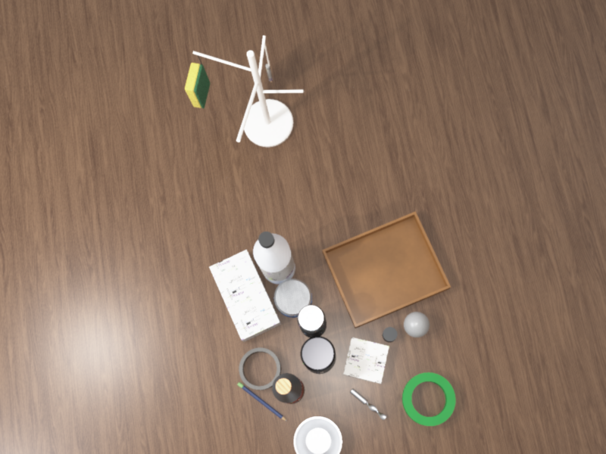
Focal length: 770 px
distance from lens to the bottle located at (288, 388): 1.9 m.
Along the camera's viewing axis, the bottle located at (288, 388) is 1.9 m out.
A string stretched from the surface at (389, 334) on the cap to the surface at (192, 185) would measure 0.7 m.
